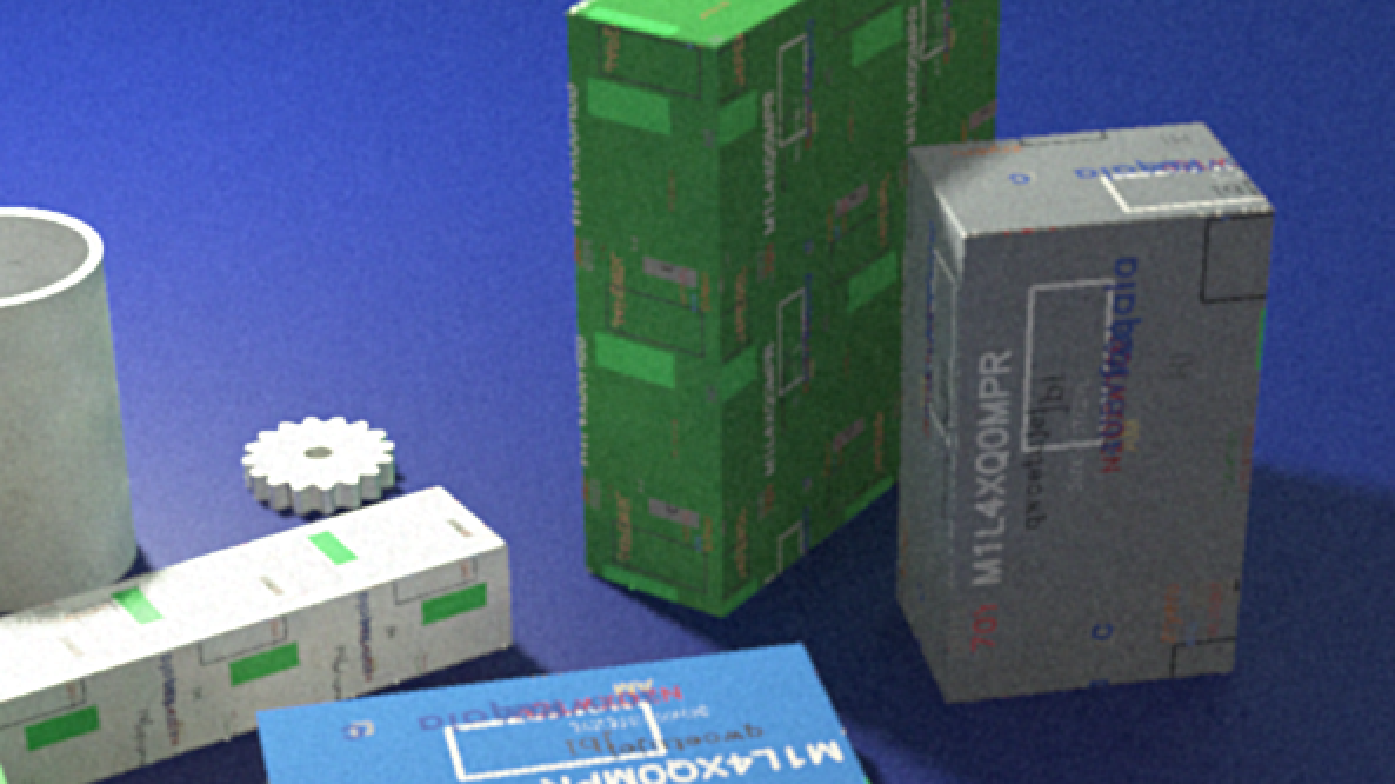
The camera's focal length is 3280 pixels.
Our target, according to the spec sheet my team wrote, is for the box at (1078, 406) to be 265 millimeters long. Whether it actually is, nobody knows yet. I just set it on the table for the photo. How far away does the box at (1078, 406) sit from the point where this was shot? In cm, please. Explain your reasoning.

Real size ≈ 17.1 cm
Edges: (1078, 687), (1092, 134)
Size in the image = sqrt((1092 - 1078)^2 + (687 - 134)^2) = 553 px
Depth = focal length * real size / size in the image = 3280 * 17.1 / 553 = 101.4 cm
